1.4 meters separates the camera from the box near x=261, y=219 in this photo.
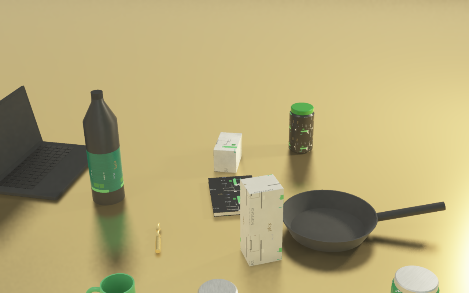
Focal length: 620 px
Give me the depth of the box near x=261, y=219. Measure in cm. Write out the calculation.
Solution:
Depth ≈ 140.0 cm (as stated)
So the depth is 140.0 cm.
